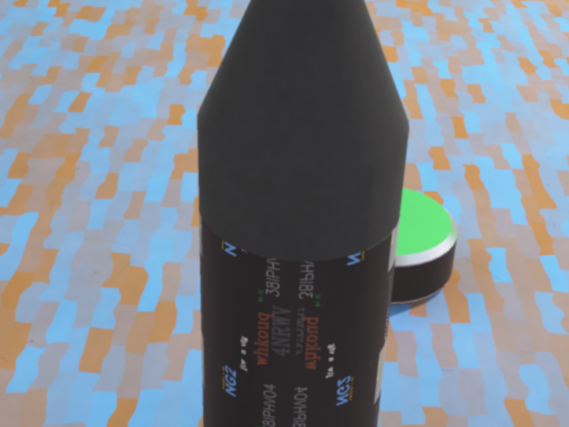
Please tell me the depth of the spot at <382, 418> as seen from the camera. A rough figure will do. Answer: 19 inches
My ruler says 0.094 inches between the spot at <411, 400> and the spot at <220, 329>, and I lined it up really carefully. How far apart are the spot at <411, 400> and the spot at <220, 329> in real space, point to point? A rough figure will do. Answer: Roughly 6 inches. The 0.094 inches figure must have the wrong number or unit.
